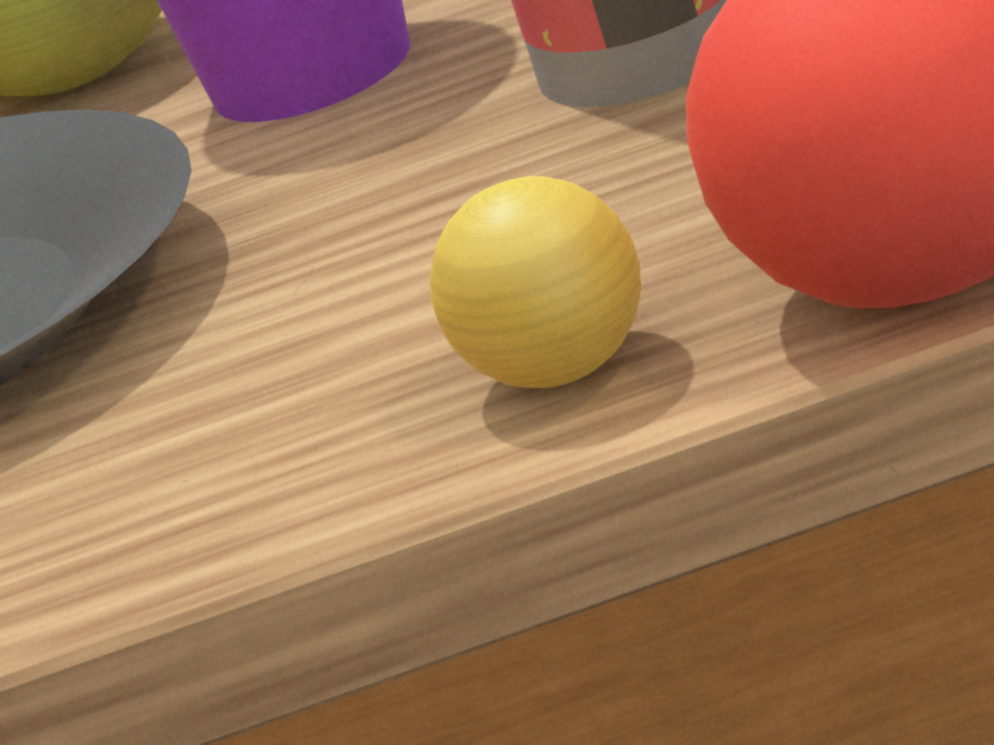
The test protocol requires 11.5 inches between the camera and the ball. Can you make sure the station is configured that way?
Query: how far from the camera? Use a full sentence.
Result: Relative to the camera, the ball sits at a depth of 23.5 inches.
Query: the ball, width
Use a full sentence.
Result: The true width of the ball is 1.7 inches.
